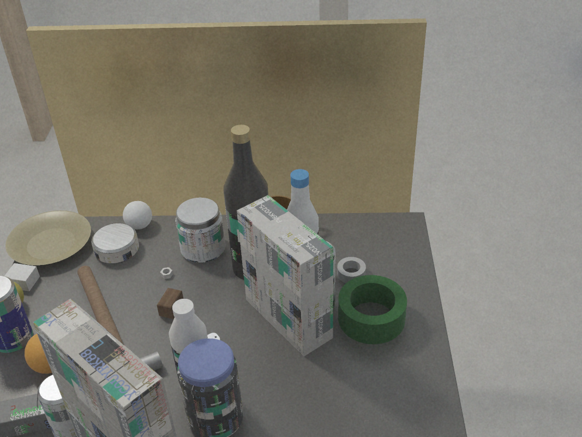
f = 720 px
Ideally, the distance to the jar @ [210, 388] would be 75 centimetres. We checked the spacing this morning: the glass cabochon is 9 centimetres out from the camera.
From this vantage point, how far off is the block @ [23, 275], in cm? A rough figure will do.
approx. 131 centimetres

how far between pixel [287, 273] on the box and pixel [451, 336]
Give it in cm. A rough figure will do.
approx. 140 centimetres

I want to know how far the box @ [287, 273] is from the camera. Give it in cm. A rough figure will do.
approx. 109 centimetres

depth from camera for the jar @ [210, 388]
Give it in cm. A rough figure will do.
approx. 98 centimetres

